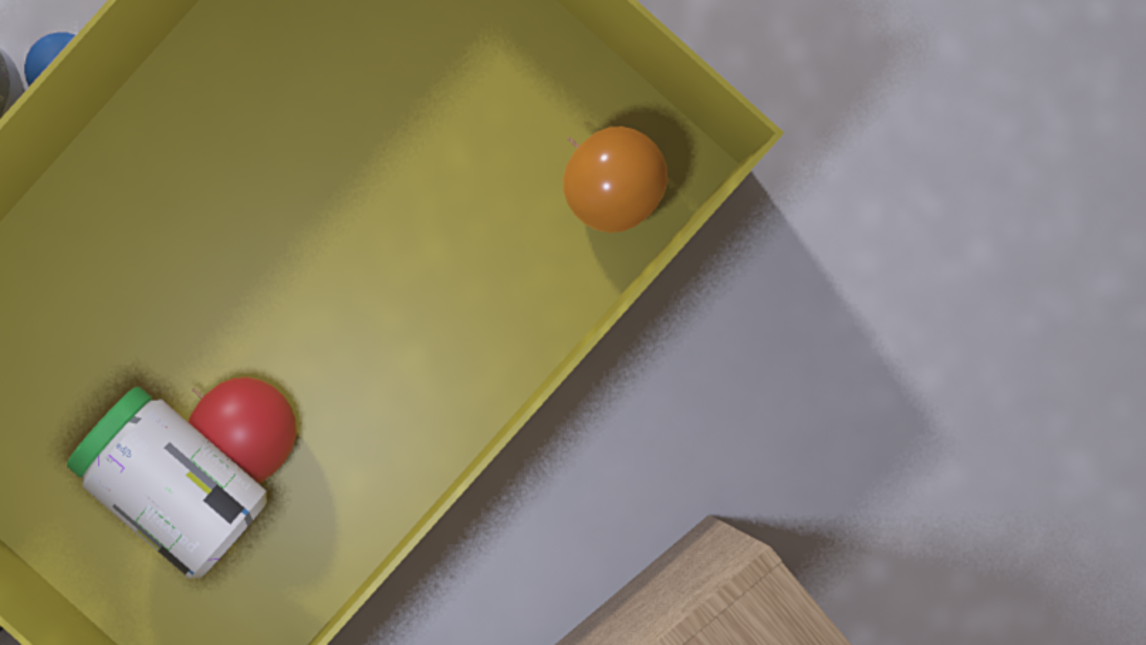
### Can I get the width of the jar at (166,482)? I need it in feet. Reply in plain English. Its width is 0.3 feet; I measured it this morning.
According to the information above, 0.3 feet.

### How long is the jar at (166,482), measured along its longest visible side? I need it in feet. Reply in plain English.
0.5 feet.

